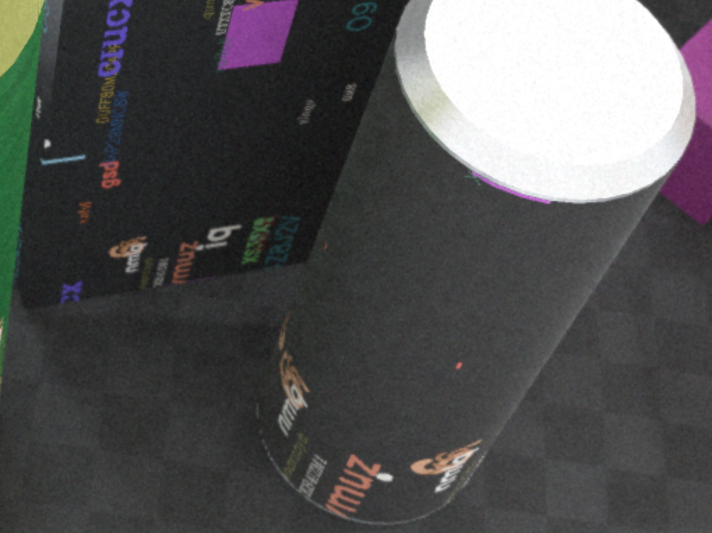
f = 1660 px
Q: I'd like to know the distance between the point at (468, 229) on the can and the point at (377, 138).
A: 23 millimeters
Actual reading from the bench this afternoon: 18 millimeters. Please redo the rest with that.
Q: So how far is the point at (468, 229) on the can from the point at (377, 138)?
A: 18 millimeters
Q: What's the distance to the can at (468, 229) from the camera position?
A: 216 millimeters
